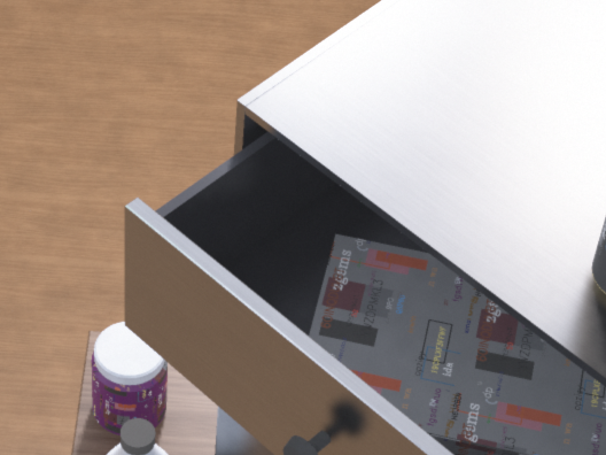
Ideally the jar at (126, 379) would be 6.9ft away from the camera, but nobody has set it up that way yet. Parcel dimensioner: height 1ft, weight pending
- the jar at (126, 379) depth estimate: 6ft.
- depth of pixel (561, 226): 4.4ft.
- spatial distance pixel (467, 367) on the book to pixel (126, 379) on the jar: 1.7ft.
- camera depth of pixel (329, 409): 4.2ft.
